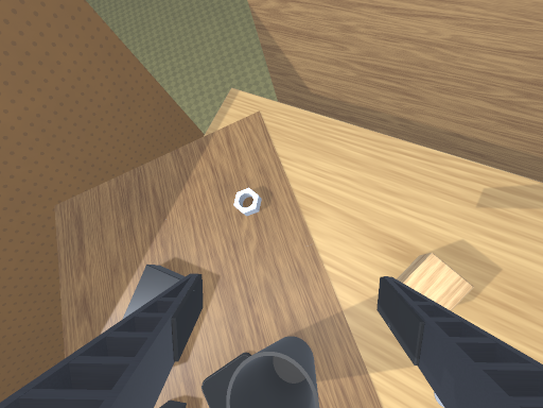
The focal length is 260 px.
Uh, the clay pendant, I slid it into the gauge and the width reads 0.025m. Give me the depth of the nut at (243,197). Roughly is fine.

0.36m

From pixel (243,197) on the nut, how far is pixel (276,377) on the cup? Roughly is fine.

0.22m

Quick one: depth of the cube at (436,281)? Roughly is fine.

0.25m

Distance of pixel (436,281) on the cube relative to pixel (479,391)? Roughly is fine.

0.22m

